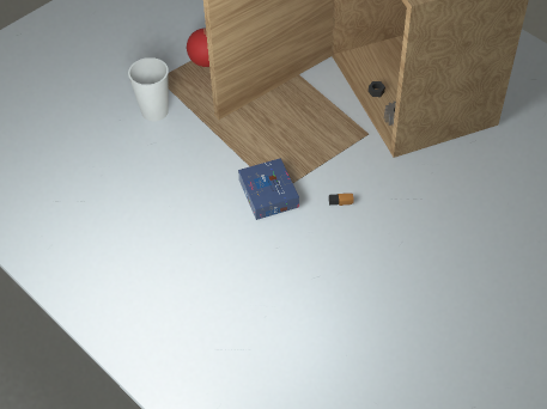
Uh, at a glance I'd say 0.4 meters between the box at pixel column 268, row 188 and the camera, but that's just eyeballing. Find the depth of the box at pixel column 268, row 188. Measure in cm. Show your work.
Real span: about 7.6 cm
Edges: (246, 195), (291, 182)
Span in pixels = sqrt((291 - 246)^2 + (195 - 182)^2) = 47 px
Focal length: about 960 px
Depth = focal length * real span / span in pixels = 960 * 7.6 / 47 = 155.2 cm
